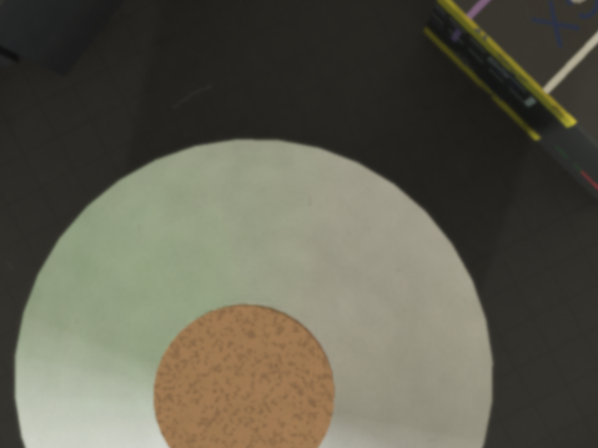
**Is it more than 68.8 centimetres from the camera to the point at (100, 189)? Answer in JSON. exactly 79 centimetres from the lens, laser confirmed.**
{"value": true}

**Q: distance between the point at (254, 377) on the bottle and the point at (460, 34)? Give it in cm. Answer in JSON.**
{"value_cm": 16.8}

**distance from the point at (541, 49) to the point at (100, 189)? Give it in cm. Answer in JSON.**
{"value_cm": 15.4}

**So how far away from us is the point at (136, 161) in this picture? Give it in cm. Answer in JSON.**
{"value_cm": 79}

